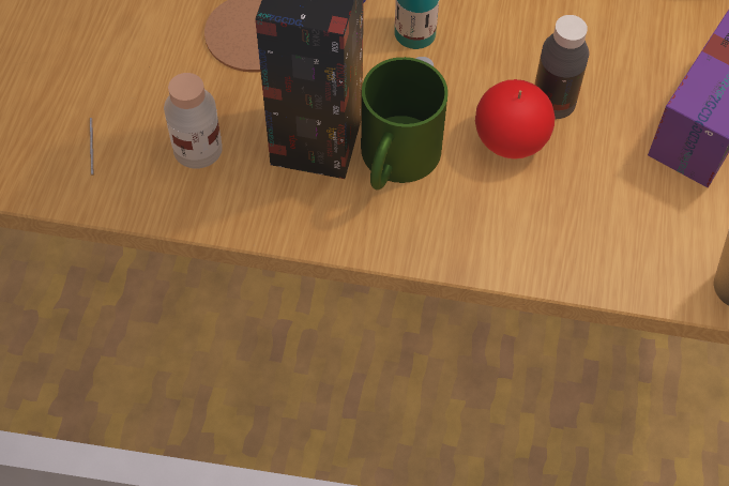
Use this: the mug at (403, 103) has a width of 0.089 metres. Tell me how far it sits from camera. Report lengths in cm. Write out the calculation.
True span ≈ 8.9 cm, as given
Endpoints: (360, 121), (443, 125)
Span in pixels = √((443 − 360)² + (125 − 121)²) = 83 px
Focal length ≈ 1230 px
Depth = focal length × true span ÷ span in pixels = 1230 × 8.9 ÷ 83 = 131.9 cm
